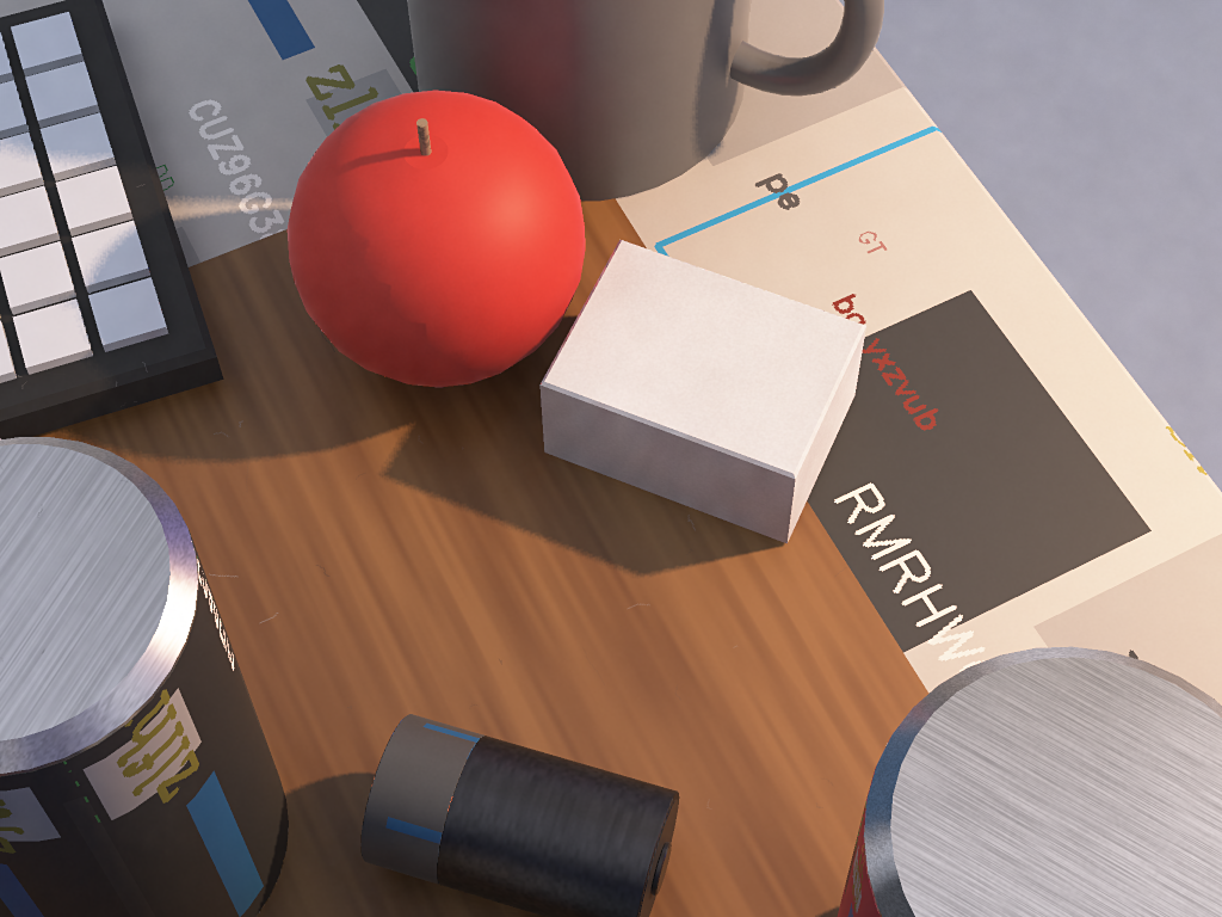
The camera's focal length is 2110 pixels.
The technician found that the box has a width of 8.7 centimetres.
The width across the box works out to 8.7 centimetres.
